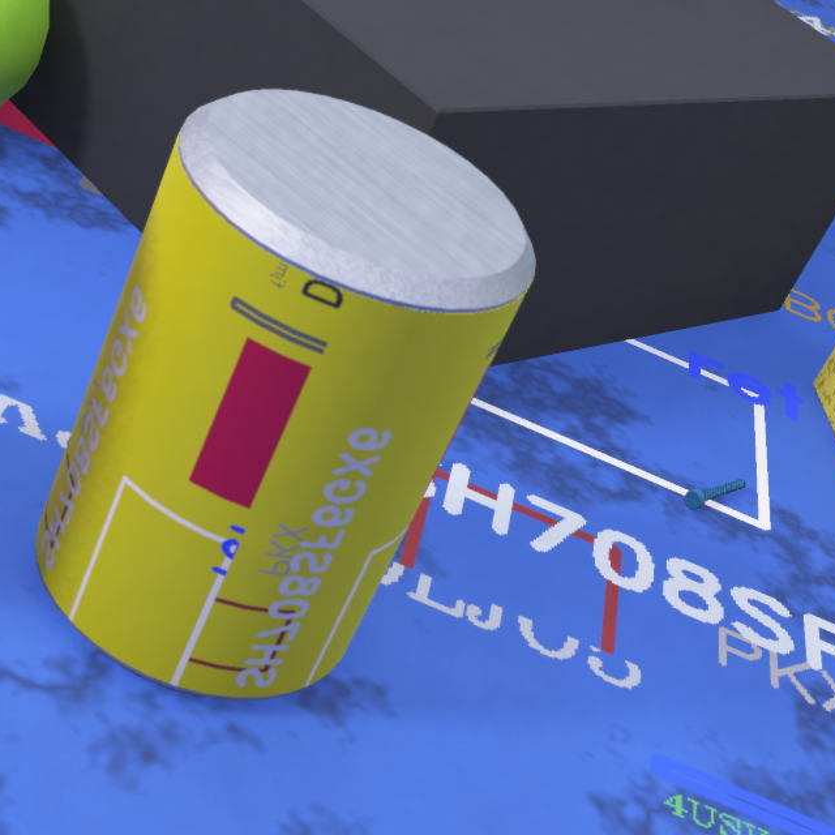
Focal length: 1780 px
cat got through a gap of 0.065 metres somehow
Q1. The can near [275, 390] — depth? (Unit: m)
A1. About 0.328 metres.

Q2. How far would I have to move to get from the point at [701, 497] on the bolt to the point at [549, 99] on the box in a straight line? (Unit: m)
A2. About 0.124 metres.

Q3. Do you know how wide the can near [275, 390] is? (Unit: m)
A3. About 0.071 metres.

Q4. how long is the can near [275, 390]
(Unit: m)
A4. About 0.126 metres.

